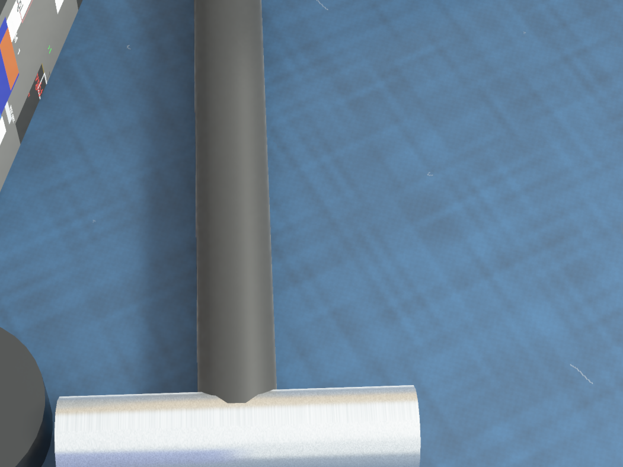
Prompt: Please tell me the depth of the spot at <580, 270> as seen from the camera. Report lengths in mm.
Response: about 514mm

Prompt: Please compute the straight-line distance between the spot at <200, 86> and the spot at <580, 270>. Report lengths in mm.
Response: about 146mm

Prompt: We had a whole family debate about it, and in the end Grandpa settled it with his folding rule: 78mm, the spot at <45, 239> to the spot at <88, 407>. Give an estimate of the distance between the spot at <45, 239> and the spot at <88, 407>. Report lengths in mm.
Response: 78mm

